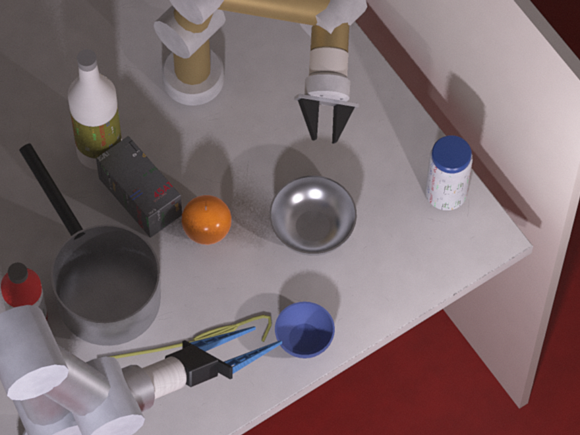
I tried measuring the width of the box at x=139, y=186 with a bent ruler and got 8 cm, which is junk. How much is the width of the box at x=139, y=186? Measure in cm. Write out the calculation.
Distance from the camera ≈ 388.3 cm
Edges: (120, 202), (157, 170)
Apparent size = sqrt((157 - 120)^2 + (202 - 170)^2) = 49 px
Focal length ≈ 2420 px
Physical size = distance from the camera * apparent size / focal length = 388.3 * 49 / 2420 = 7.9 cm
